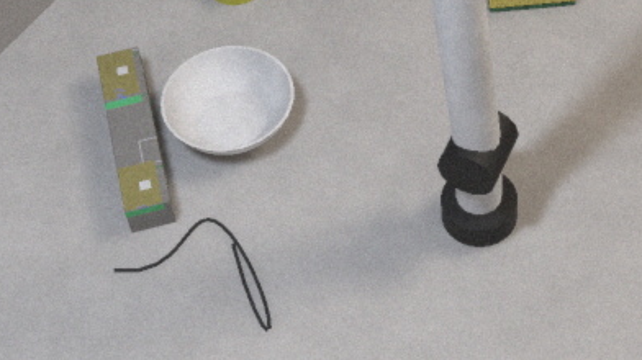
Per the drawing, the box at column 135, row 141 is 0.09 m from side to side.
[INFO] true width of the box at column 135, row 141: 0.09 m
